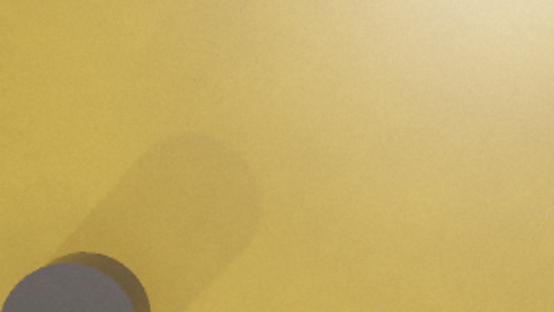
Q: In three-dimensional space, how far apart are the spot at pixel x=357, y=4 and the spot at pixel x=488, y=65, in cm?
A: Close to 4.9 centimetres.
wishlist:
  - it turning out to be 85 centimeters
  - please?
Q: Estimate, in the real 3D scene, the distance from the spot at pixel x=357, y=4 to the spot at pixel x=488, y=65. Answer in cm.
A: Looks like 4.9 centimetres.
